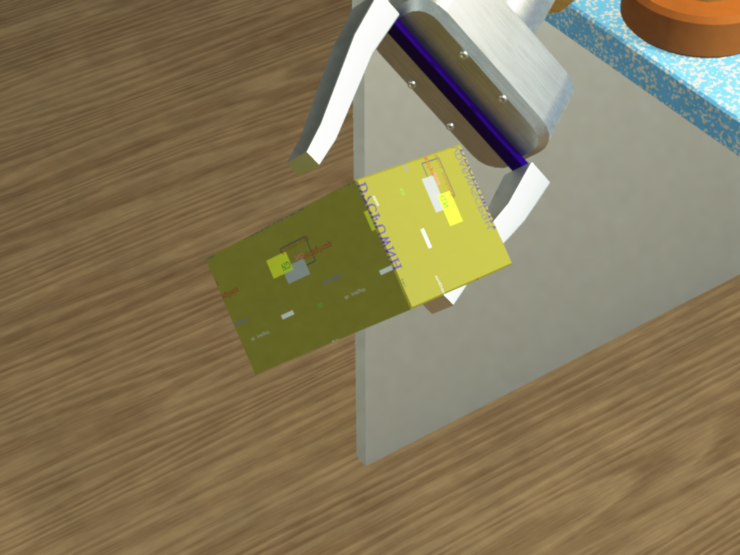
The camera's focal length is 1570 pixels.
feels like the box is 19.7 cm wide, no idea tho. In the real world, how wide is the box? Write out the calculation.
Distance from the camera ≈ 74.0 cm
Endpoints: (329, 193), (384, 320)
Size in the image = √((384 − 329)² + (320 − 193)²) = 138 px
True size = distance from the camera × size in the image / focal length = 74.0 × 138 / 1570 = 6.5 cm
